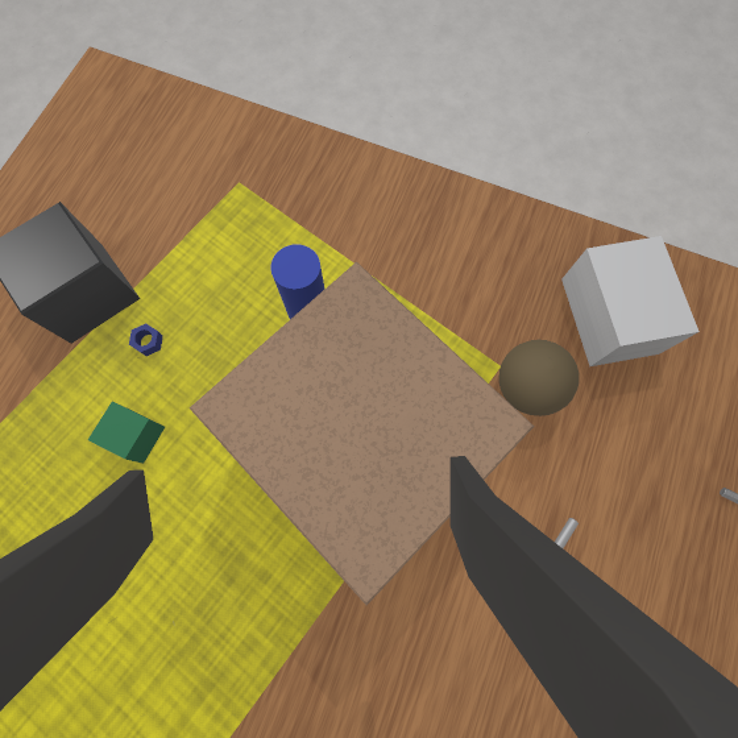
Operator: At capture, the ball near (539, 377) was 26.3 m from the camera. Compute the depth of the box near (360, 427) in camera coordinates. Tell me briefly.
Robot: Estimated at 20.1 cm.
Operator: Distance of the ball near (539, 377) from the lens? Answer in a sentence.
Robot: It looks closer to 26.3 cm, so I'd double-check that 26.3 m.
